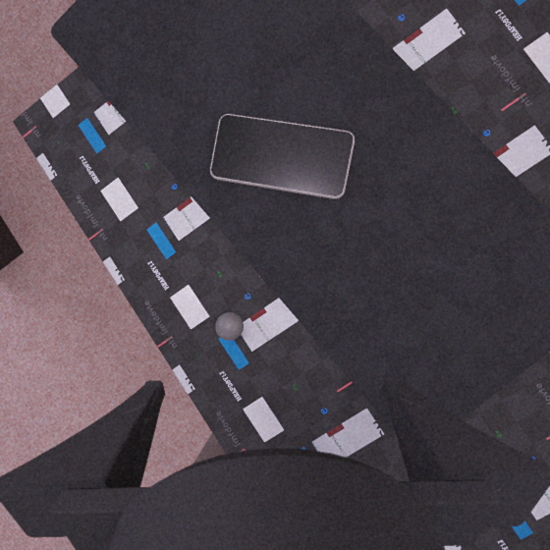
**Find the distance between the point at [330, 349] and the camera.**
Roughly 35.4 cm.

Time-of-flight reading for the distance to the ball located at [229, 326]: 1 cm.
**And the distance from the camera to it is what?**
I think there's been a mix-up: it looks like 33.8 cm, not 1 cm.

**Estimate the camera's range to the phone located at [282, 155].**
Maybe 35 cm.

